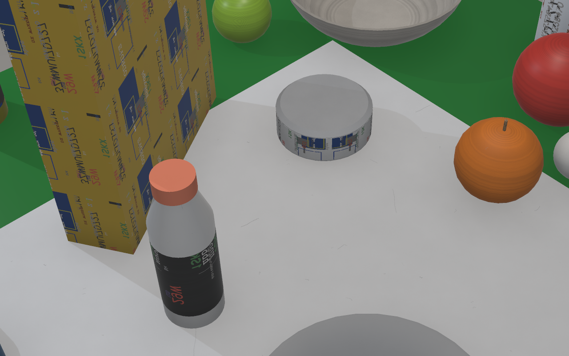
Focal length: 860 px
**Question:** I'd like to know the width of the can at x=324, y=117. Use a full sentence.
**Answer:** For the can at x=324, y=117, the width is 0.082 m.

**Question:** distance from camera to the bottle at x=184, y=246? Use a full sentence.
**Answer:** The bottle at x=184, y=246 sits 0.565 m from the camera.

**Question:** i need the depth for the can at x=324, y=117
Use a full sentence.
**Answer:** Measured from the camera, the can at x=324, y=117 is 0.737 m away.

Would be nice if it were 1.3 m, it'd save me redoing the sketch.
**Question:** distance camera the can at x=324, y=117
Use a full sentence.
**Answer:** The distance between the lens and the can at x=324, y=117 is 0.737 m.

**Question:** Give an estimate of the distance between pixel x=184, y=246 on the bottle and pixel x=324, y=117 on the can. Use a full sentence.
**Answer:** From pixel x=184, y=246 on the bottle to pixel x=324, y=117 on the can it is 0.221 m.

